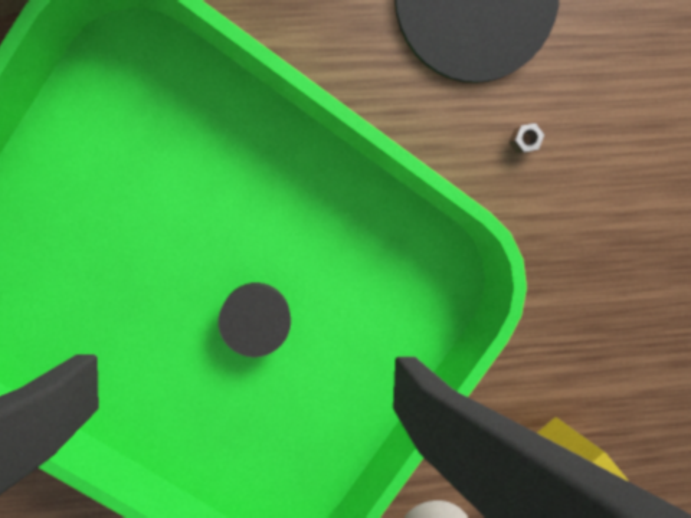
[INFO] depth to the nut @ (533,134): 0.286 m
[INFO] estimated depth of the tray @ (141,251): 0.253 m
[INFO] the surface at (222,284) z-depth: 0.264 m
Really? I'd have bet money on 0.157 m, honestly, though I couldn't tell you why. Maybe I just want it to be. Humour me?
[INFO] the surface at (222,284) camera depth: 0.264 m
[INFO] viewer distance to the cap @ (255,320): 0.254 m
